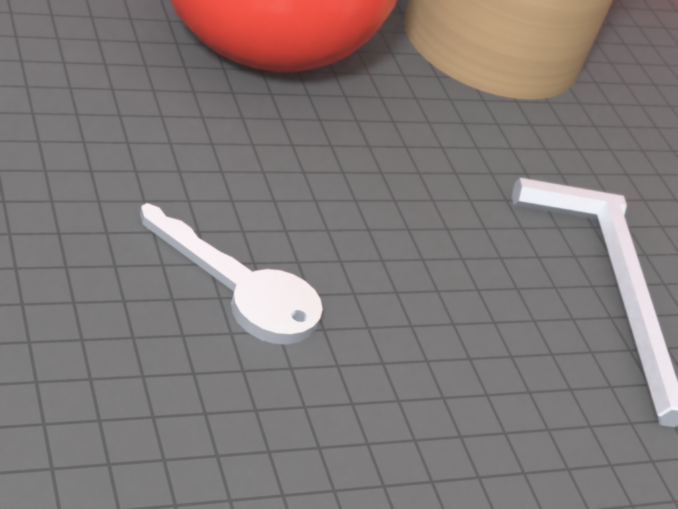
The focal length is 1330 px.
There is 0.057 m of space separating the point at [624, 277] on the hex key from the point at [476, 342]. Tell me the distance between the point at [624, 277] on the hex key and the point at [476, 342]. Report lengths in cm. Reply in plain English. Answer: The direct distance between the point at [624, 277] on the hex key and the point at [476, 342] works out to 5.7 cm.
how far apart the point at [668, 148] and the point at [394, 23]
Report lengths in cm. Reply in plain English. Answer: The direct distance between the point at [668, 148] and the point at [394, 23] works out to 10.5 cm.
